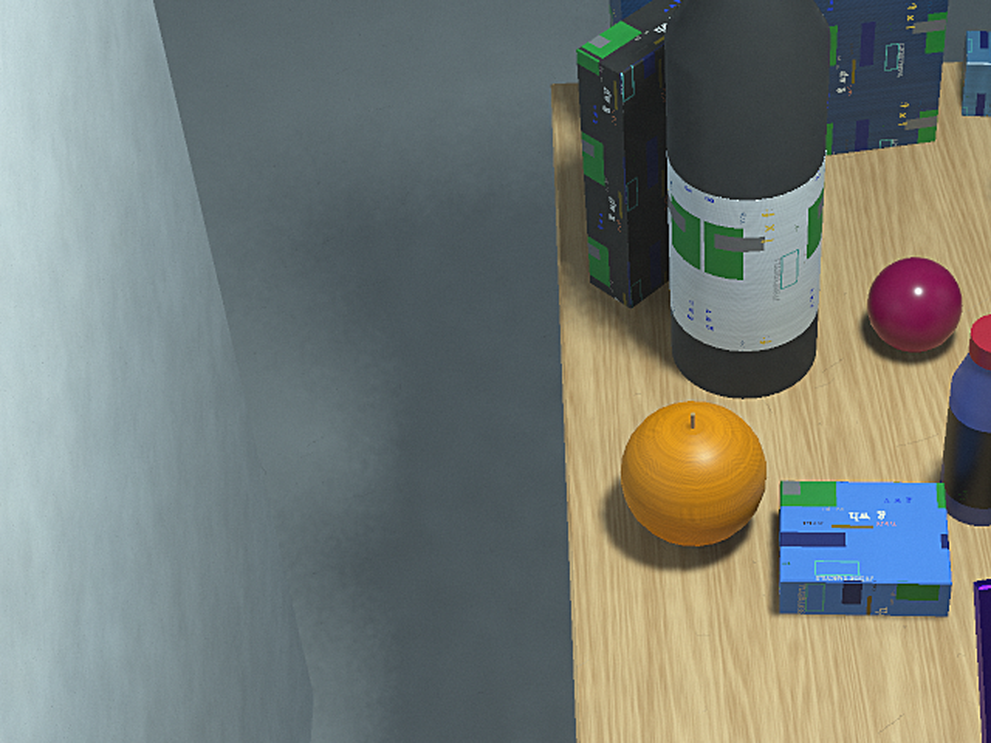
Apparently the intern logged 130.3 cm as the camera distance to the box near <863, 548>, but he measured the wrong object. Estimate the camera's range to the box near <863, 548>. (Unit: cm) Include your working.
True size: about 9.0 cm
Edges: (779, 548), (948, 548)
Size in the image = 948 - 779 = 169 px
Focal length: about 2120 px
Depth = focal length * true size / size in the image = 2120 * 9.0 / 169 = 112.9 cm
